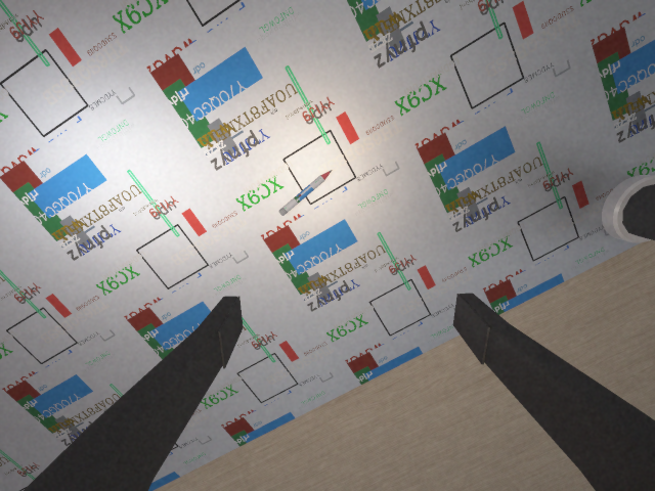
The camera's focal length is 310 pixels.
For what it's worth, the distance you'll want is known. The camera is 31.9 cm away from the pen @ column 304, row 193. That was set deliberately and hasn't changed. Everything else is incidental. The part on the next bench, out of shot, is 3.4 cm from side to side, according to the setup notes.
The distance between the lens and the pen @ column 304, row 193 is 31.9 cm.
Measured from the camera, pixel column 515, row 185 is 33.4 cm away.
